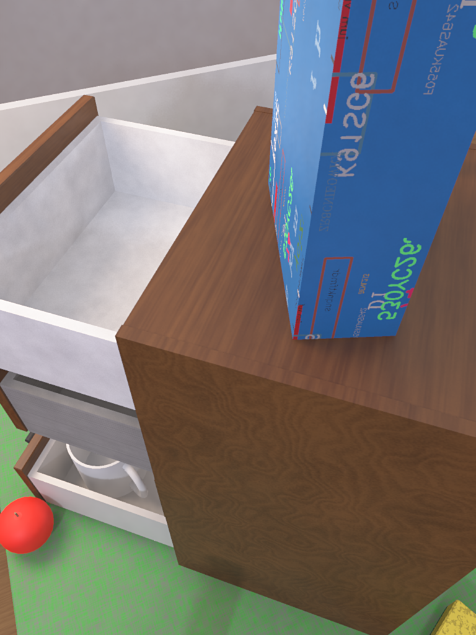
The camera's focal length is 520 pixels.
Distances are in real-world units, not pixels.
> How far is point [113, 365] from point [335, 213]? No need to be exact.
20 cm
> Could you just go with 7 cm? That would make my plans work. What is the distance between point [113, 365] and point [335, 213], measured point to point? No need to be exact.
20 cm
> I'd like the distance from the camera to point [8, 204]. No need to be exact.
42 cm
